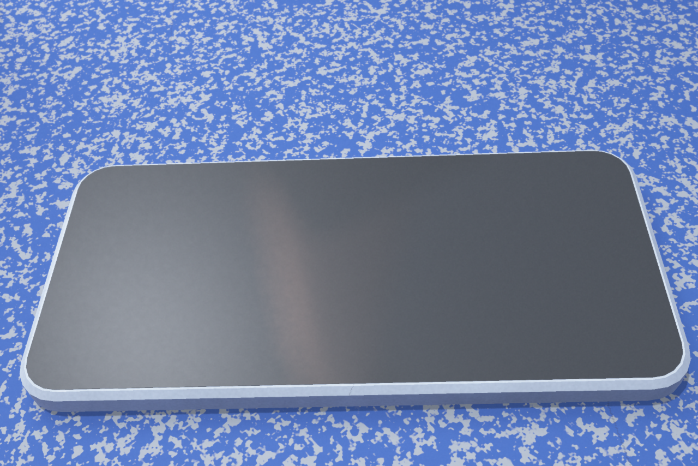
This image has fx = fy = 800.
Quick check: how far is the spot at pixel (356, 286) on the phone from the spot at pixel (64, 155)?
0.1 metres

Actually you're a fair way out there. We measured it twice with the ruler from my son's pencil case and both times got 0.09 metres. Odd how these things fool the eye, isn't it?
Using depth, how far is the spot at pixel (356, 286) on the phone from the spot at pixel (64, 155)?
0.09 metres

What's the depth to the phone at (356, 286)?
0.17 metres

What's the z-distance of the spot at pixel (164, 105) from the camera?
0.22 metres

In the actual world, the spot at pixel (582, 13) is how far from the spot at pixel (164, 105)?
0.12 metres

